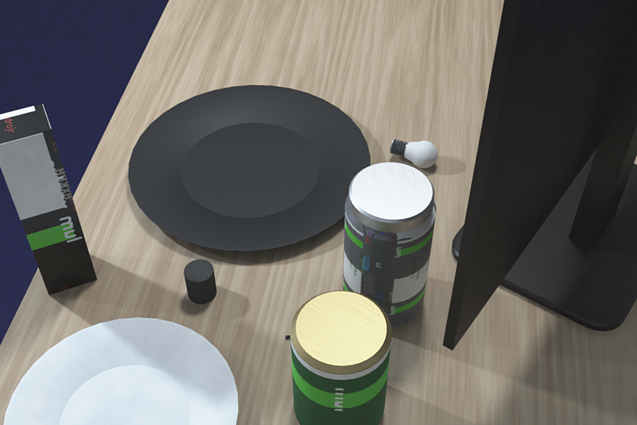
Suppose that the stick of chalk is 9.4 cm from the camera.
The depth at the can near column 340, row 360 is 59.6 cm.
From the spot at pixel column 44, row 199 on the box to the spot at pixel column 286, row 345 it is 23.8 cm.
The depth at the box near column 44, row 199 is 69.7 cm.
